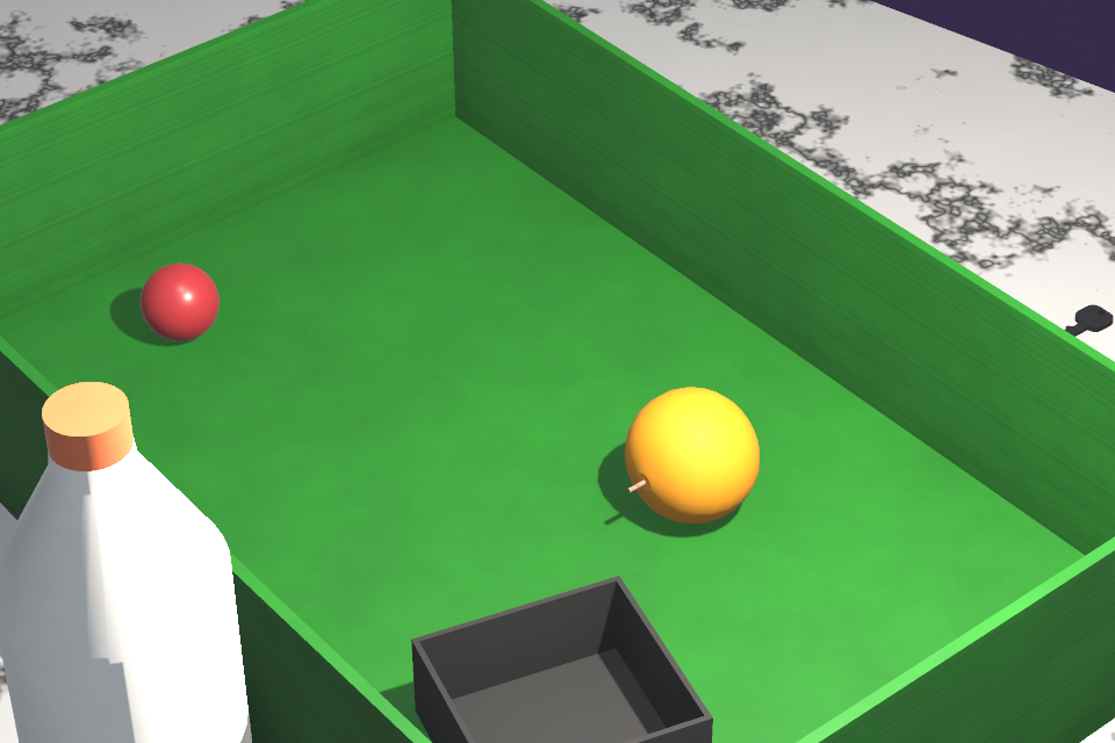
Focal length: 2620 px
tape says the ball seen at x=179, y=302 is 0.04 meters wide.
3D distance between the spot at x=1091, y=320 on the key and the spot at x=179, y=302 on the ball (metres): 0.48
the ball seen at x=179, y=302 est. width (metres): 0.04
